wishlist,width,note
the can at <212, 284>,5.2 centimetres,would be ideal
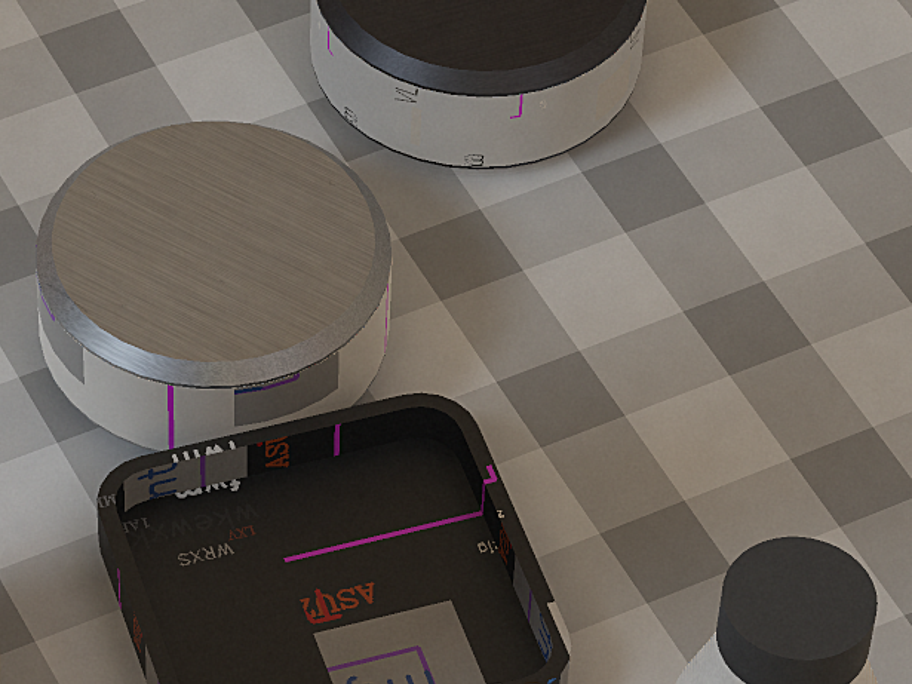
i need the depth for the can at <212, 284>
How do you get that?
Physical span ≈ 8.5 cm
Edges: (39, 317), (389, 235)
Apparent span = √((389 − 39)² + (317 − 235)²) = 359 px
Focal length ≈ 4240 px
Distance = focal length × physical span ÷ apparent span = 4240 × 8.5 ÷ 359 = 100.4 cm
